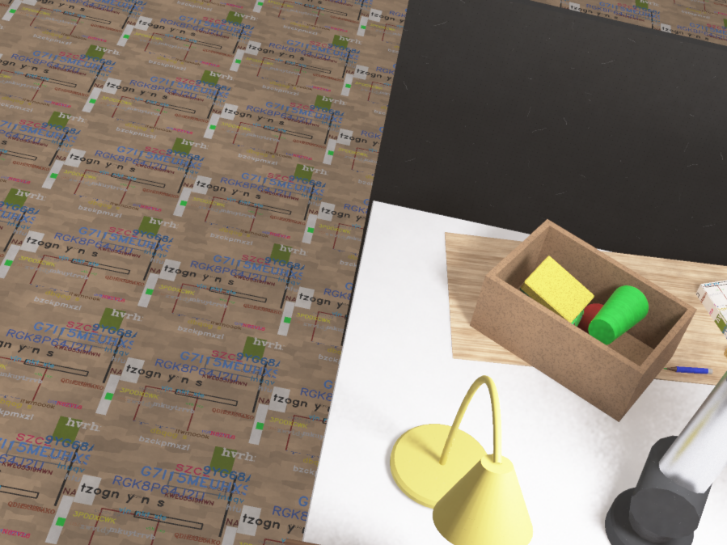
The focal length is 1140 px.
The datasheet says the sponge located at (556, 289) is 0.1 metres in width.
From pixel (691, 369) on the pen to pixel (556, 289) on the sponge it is 0.3 metres.
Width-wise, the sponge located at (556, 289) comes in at 0.1 metres.
